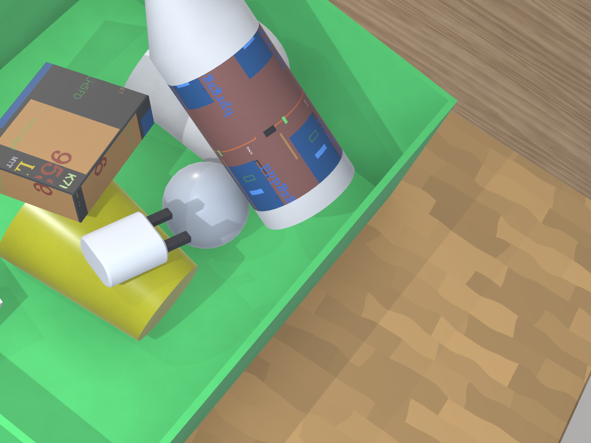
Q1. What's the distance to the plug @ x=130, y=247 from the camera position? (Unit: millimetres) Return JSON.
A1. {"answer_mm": 1028}

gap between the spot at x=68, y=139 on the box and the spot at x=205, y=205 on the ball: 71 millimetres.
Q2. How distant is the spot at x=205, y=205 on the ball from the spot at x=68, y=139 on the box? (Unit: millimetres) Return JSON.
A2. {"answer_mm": 71}

